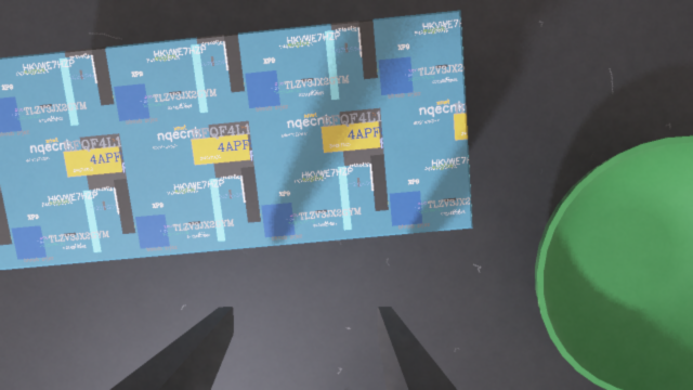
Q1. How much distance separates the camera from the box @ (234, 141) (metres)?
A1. Estimated at 0.153 m.

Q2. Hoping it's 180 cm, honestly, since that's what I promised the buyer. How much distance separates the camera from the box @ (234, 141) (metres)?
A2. It's roughly 0.153 m from the lens.

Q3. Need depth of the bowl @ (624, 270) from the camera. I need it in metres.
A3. Its depth is about 0.23 m.

